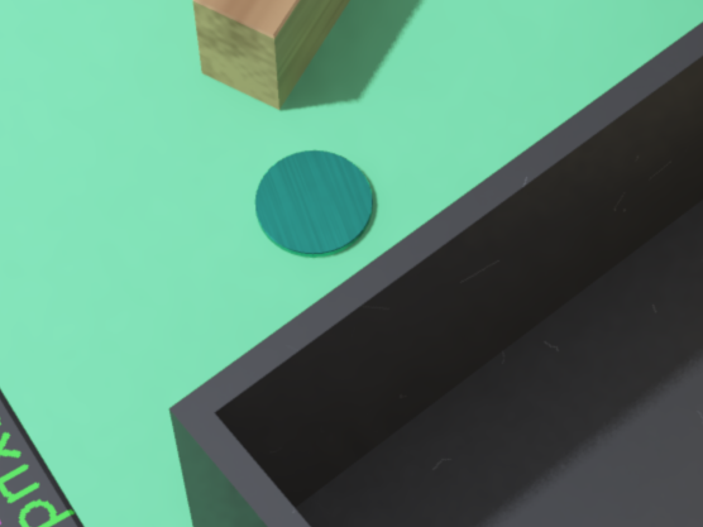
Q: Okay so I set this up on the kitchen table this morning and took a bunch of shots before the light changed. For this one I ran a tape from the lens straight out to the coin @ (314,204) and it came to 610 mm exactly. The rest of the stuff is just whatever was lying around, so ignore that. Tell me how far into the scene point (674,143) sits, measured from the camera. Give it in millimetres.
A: 558 mm
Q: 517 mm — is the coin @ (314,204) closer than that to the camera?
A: no
